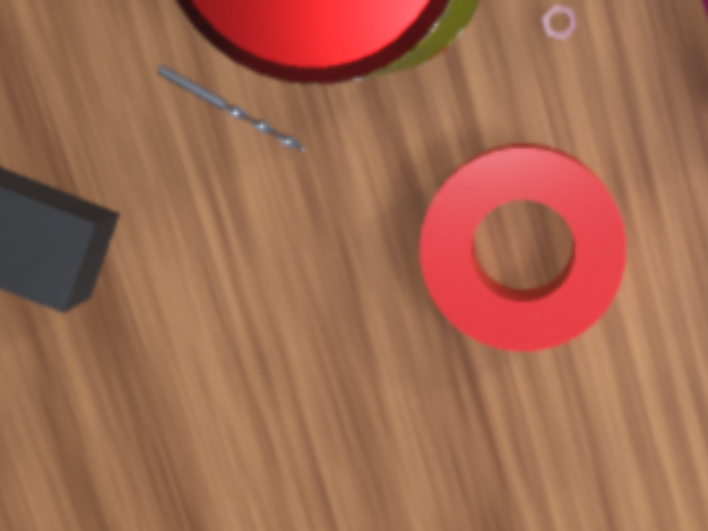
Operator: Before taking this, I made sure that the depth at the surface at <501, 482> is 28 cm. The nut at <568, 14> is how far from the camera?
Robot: 25 cm.
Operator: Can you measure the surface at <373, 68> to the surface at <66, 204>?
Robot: 11 cm.
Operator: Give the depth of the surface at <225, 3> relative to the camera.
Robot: 18 cm.
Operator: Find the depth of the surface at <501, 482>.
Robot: 28 cm.
